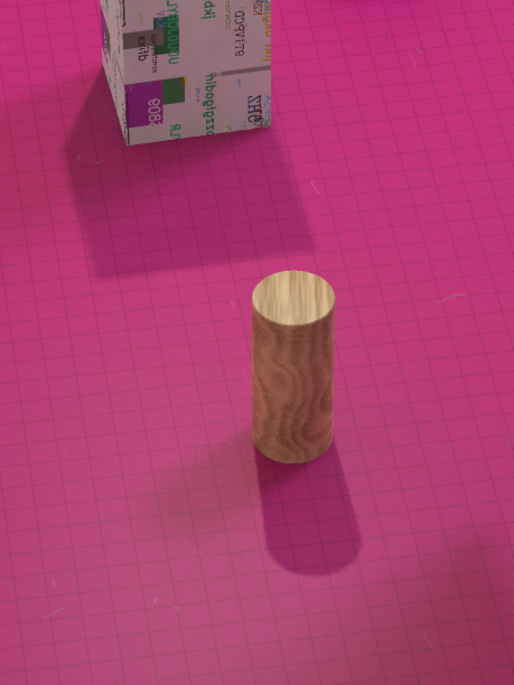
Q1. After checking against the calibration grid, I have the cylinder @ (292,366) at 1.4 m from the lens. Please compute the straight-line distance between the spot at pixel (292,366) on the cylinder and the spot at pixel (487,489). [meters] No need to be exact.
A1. 0.1

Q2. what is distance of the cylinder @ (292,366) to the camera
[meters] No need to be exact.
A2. 1.4

